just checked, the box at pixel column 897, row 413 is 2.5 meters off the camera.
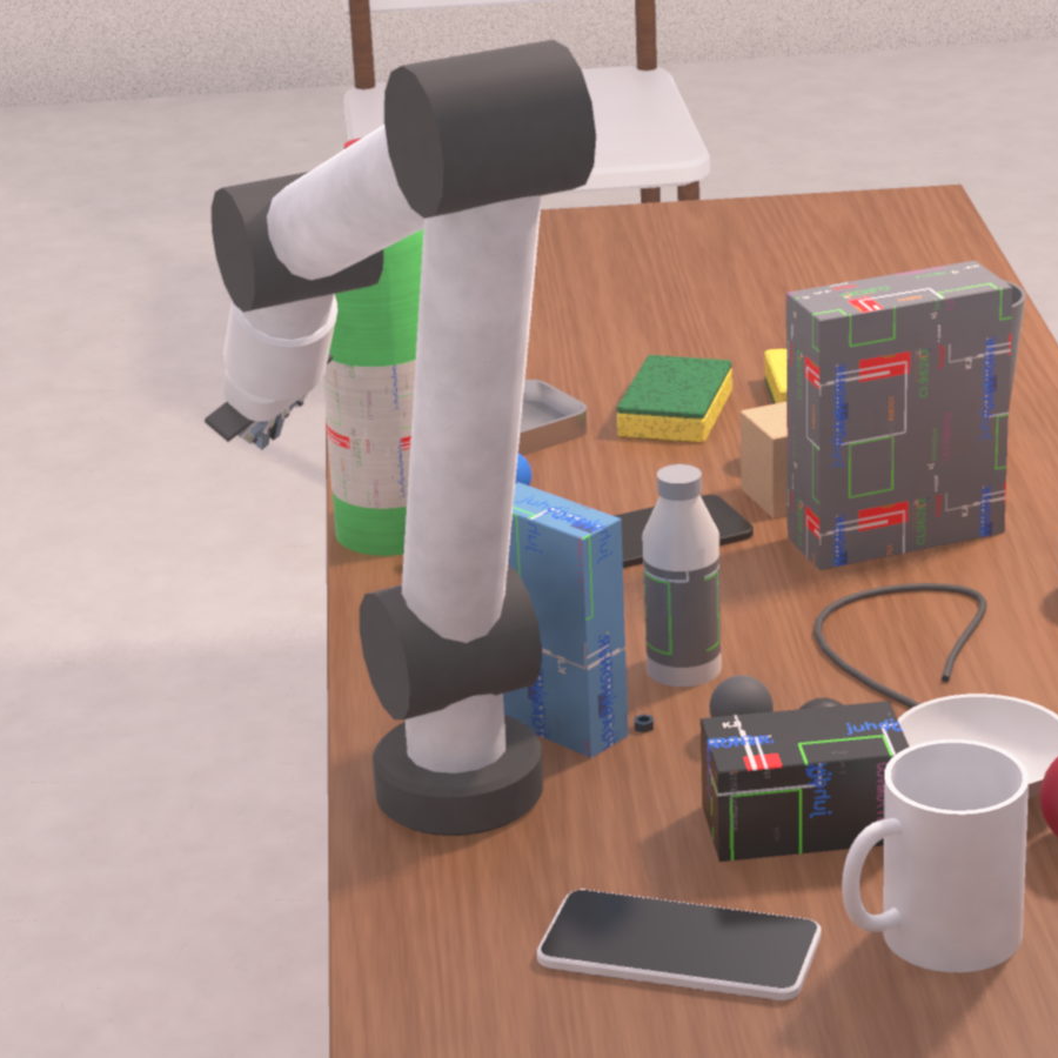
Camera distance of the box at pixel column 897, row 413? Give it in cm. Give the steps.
Depth ≈ 250.0 cm, as given
No estimate is needed, so the answer is 250.0 cm.
